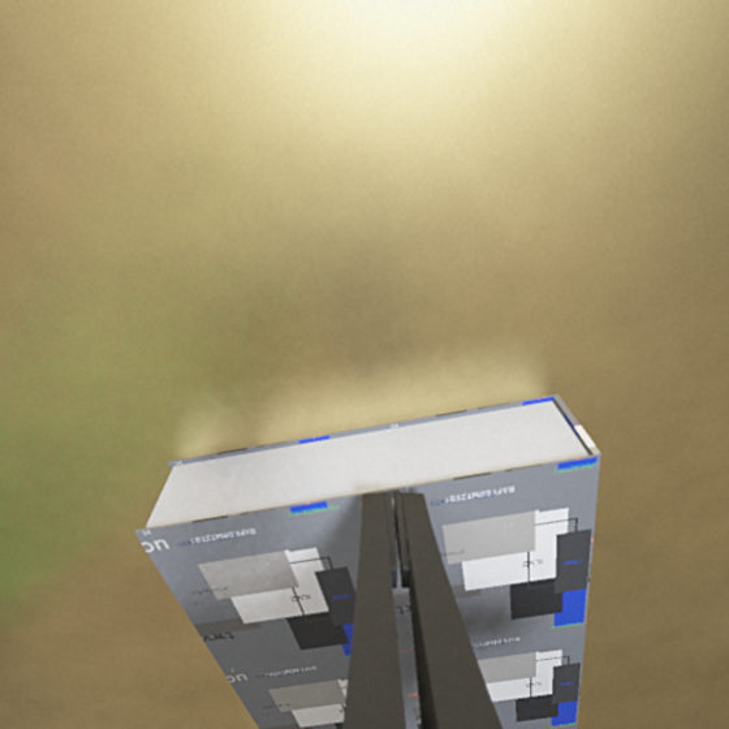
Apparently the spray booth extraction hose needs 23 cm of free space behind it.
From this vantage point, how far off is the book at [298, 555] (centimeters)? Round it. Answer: approximately 16 cm
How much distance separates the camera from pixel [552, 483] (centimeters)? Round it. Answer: approximately 14 cm
